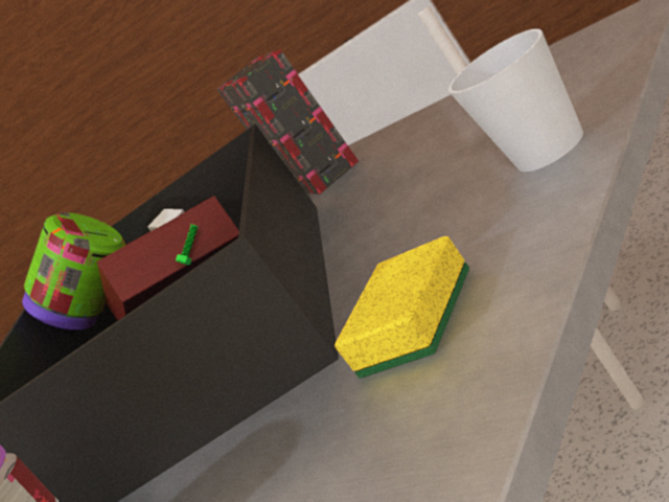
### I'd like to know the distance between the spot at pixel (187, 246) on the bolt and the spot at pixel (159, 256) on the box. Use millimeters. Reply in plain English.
As the crow flies, the spot at pixel (187, 246) on the bolt to the spot at pixel (159, 256) on the box is 31mm.

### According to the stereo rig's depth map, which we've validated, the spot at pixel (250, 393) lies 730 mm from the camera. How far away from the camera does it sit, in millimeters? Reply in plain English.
The range from the camera to the spot at pixel (250, 393) is 730mm.

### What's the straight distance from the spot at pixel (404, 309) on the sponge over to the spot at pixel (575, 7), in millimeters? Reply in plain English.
A string stretched from the spot at pixel (404, 309) on the sponge to the spot at pixel (575, 7) would measure 2630mm.

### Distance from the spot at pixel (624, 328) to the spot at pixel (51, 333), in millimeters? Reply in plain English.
The vector from the spot at pixel (51, 333) to the spot at pixel (624, 328) has a length of 1484mm.

